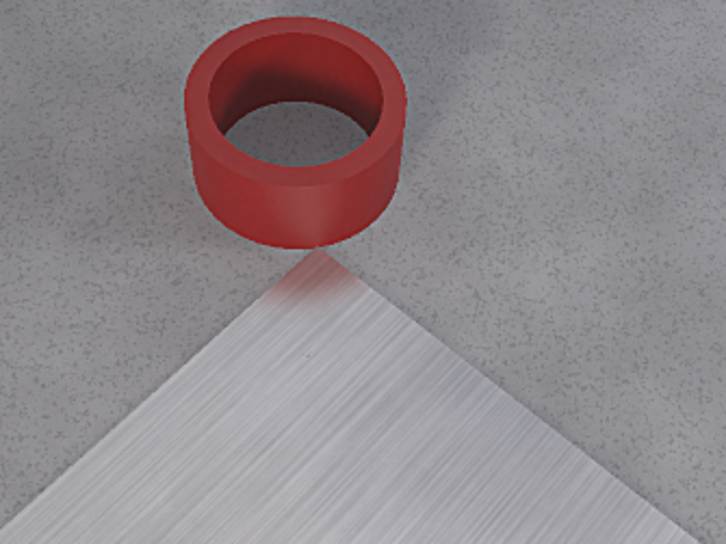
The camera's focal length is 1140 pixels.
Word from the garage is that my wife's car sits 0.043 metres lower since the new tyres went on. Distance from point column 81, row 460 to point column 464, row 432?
My estimate is 0.154 metres.

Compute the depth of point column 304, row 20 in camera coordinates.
The camera is 0.528 metres from point column 304, row 20.

